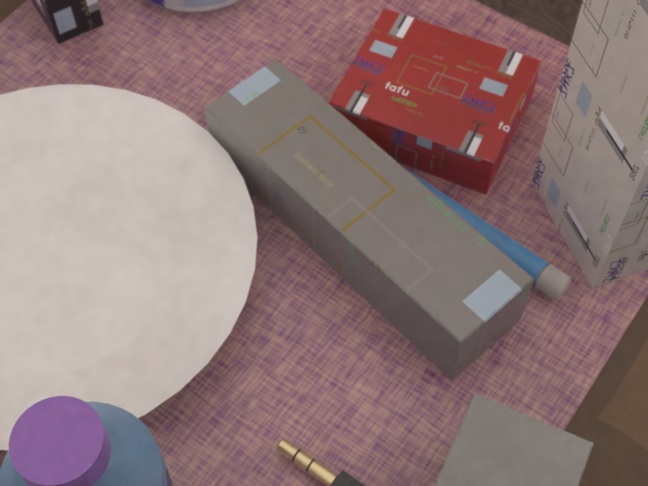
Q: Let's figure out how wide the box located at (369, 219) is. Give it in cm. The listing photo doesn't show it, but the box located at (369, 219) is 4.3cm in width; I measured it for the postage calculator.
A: 4.3cm wide.
